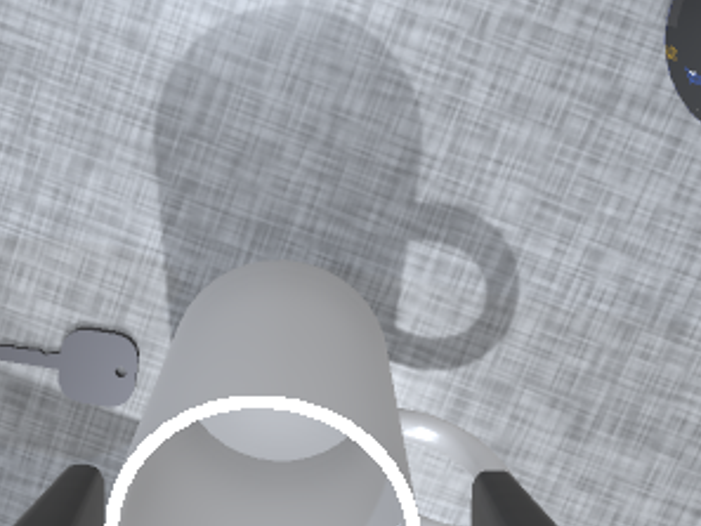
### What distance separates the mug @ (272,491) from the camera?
0.328 m or so.

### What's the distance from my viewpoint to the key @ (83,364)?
Looks like 0.337 m.

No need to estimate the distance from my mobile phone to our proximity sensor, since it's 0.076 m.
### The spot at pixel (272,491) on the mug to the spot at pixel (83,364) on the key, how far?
Estimated: 0.078 m.

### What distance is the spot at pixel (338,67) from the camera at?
Roughly 0.314 m from the viewpoint.

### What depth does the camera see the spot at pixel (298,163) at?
The depth is 0.322 m.

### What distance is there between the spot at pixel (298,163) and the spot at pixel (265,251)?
0.032 m

